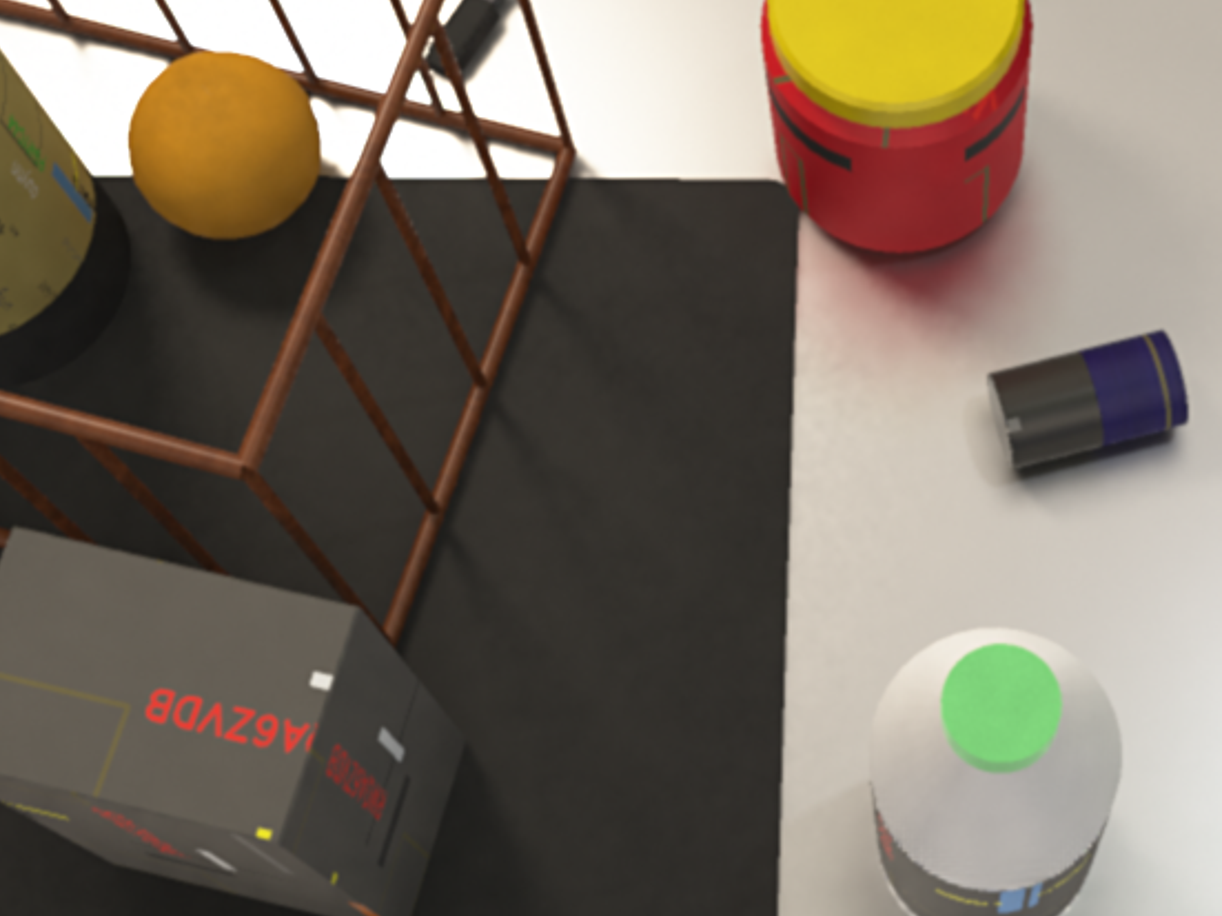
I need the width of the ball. about 2.4 inches
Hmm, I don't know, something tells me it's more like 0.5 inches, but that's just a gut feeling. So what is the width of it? about 2.4 inches
